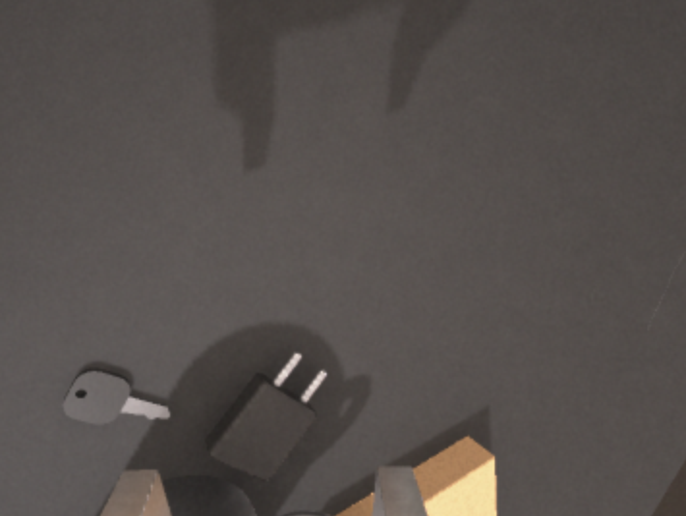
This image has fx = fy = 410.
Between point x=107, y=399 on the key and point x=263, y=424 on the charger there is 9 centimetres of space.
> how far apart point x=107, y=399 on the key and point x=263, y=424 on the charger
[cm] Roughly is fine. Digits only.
9
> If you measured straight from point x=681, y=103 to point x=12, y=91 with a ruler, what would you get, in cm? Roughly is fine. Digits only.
53
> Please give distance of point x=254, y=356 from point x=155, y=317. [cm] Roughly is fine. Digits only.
7
